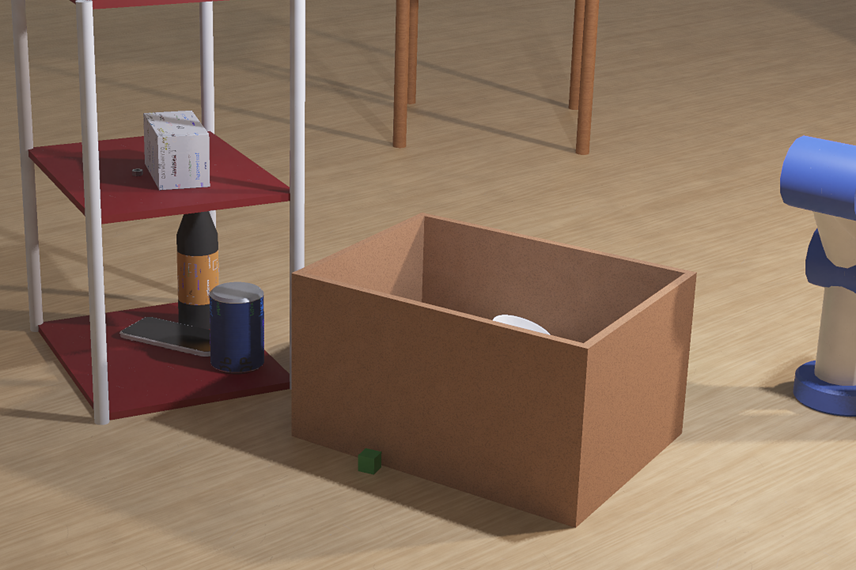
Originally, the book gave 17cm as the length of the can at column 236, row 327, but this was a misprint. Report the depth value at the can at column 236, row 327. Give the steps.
Actual span ≈ 12.4 cm
Edges: (236, 282), (236, 373)
Span in the image = 373 - 282 = 91 px
Focal length ≈ 1570 px
Distance = focal length × actual span / span in the image = 1570 × 12.4 / 91 = 213.9 cm
